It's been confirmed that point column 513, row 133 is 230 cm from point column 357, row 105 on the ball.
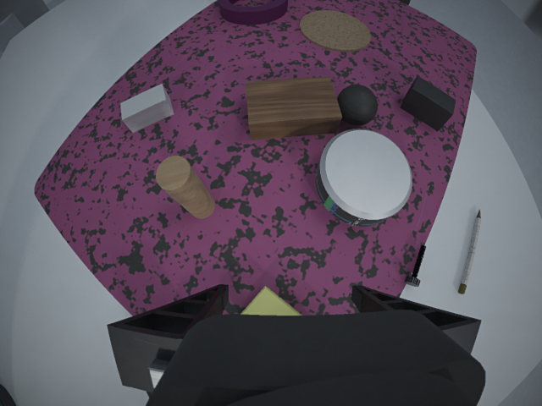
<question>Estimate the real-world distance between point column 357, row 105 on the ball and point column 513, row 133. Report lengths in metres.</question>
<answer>It's 2.3 m, as stated.</answer>
